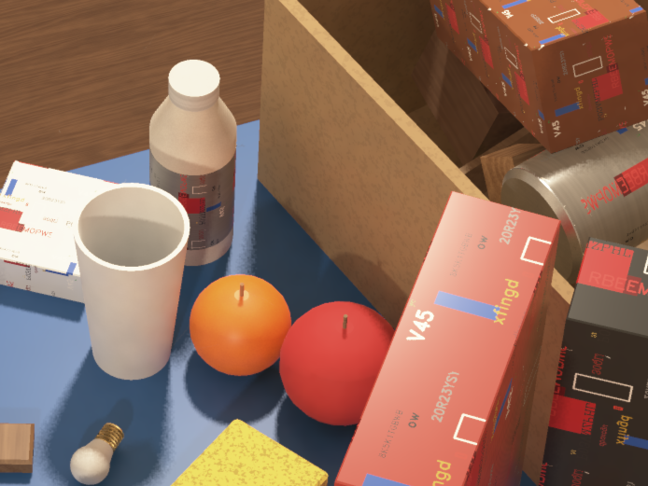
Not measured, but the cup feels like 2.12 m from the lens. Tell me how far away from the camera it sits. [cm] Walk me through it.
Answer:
True size ≈ 5.7 cm
Edges: (81, 281), (181, 281)
Size in the image = 181 - 81 = 100 px
Focal length ≈ 3190 px
Depth = focal length * true size / size in the image = 3190 * 5.7 / 100 = 181.8 cm
